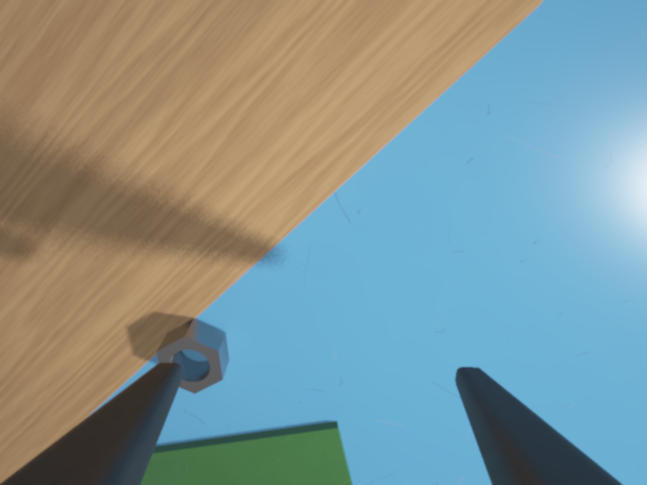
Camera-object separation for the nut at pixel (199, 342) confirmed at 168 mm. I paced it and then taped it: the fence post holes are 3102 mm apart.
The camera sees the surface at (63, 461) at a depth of 86 mm.
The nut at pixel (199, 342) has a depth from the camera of 168 mm.
